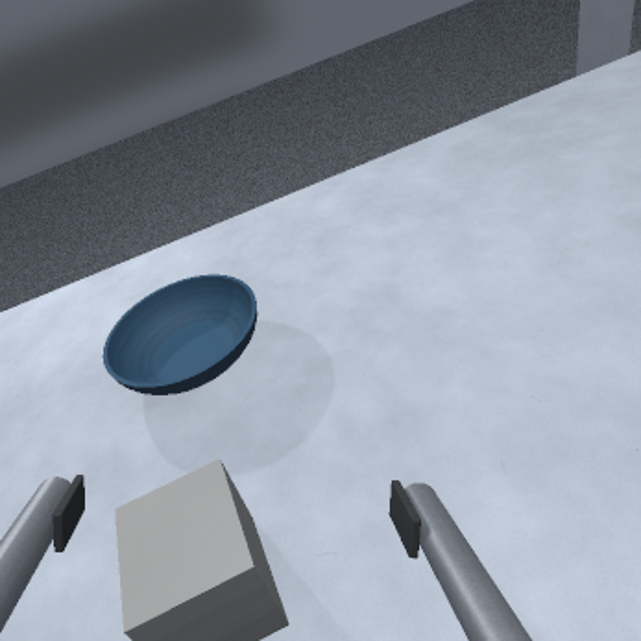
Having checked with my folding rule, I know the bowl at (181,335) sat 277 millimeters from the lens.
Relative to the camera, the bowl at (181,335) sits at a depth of 277 millimeters.
